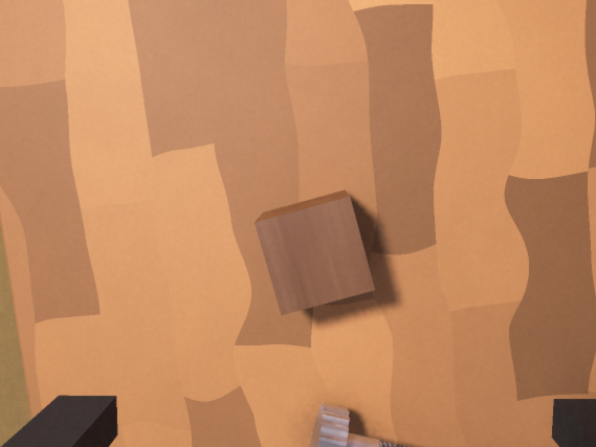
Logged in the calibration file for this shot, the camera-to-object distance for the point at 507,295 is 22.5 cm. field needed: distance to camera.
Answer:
22.5 cm
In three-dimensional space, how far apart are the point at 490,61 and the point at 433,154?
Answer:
4.1 cm
